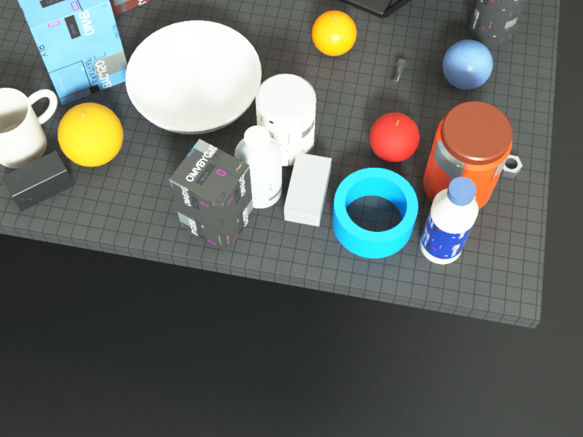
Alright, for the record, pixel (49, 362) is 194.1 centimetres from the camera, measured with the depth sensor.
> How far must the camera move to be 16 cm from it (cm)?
That comes to 178.1 cm.
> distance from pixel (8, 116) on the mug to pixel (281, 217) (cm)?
Straight line: 38.9 cm.
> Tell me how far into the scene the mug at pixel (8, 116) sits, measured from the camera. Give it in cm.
That's 112.3 cm.
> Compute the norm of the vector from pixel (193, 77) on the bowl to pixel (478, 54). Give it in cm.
Straight line: 38.7 cm.
